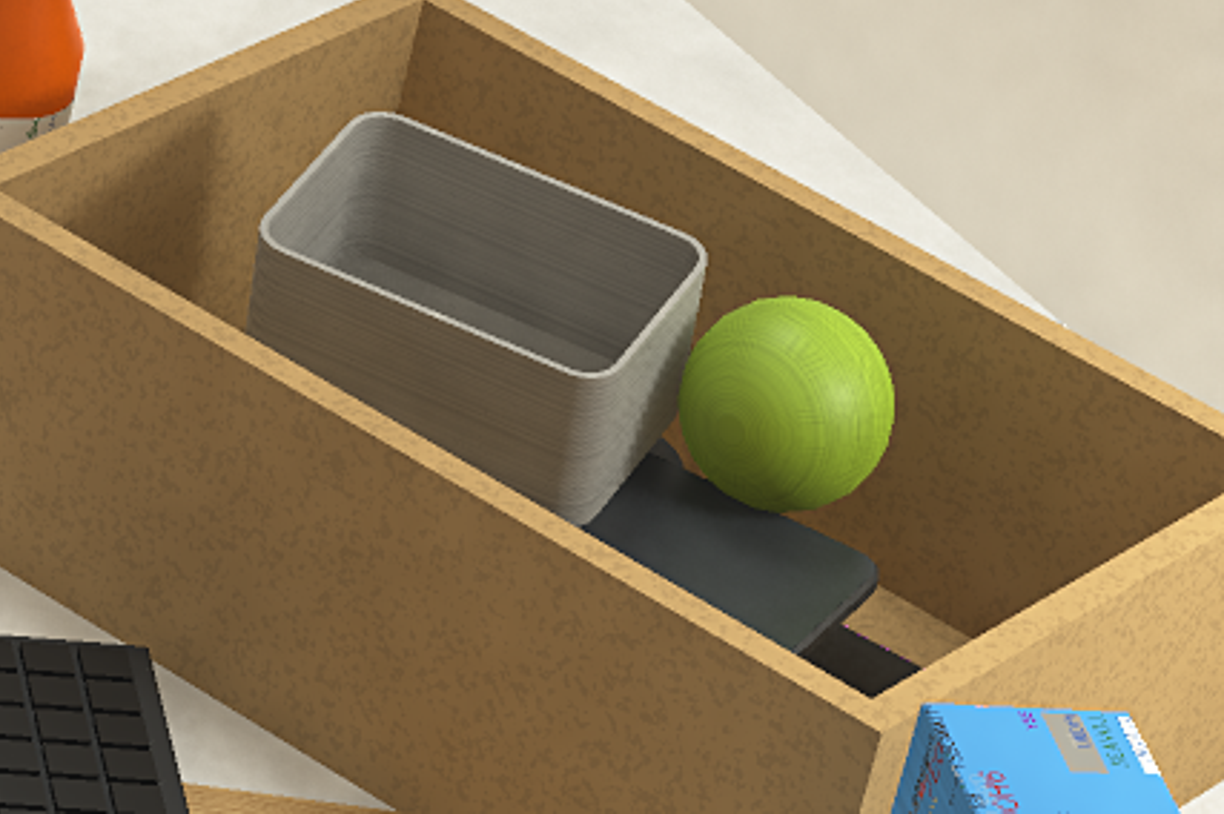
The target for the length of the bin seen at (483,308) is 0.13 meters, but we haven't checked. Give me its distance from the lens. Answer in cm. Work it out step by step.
Real size ≈ 14.6 cm
Edge pixels: (293, 184), (677, 407)
Apparent size = √((677 − 293)² + (407 − 184)²) = 444 px
Focal length ≈ 7910 px
Depth = focal length × real size ÷ apparent size = 7910 × 14.6 ÷ 444 = 260.1 cm
